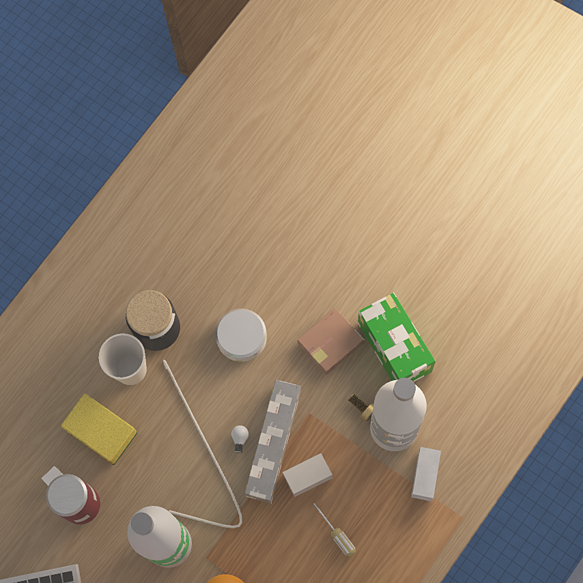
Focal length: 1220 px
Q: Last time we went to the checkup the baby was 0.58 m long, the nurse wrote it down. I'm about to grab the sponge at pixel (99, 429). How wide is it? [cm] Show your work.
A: Distance ≈ 201.2 cm
Endpoints: (86, 446), (111, 411)
Apparent size = √((111 - 86)² + (446 - 411)²) = 43 px
Actual size = distance × apparent size / focal length = 201.2 × 43 / 1220 = 7.1 cm
